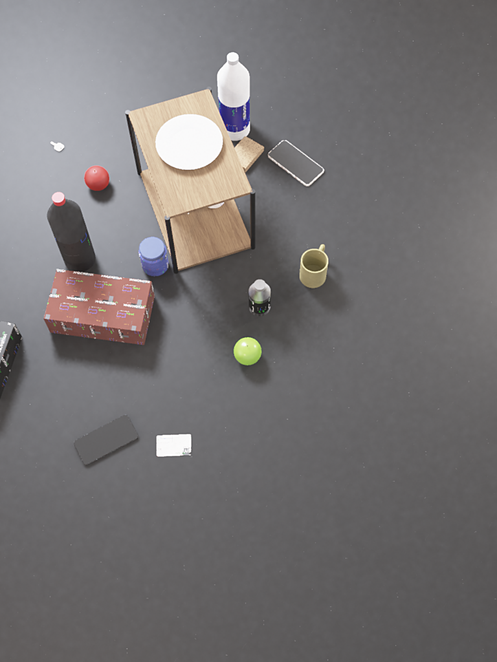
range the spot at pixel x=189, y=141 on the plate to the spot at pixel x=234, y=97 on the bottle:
0.9 feet
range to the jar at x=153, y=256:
8.1 feet
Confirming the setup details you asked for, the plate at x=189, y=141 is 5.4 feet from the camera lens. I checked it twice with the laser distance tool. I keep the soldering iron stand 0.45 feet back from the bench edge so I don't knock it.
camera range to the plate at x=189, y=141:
5.4 feet
